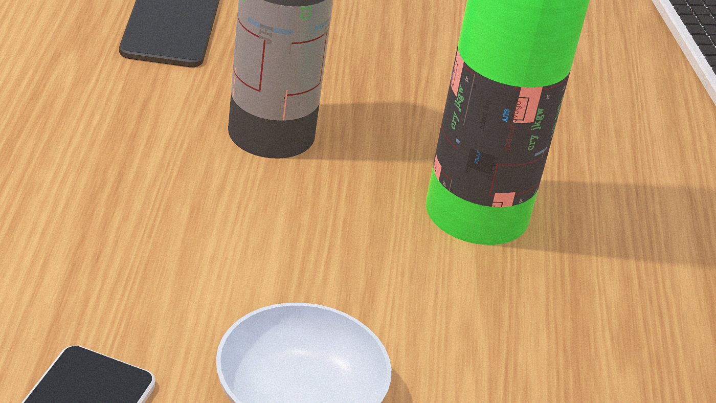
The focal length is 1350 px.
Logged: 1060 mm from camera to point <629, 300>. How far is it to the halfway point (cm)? 53cm.
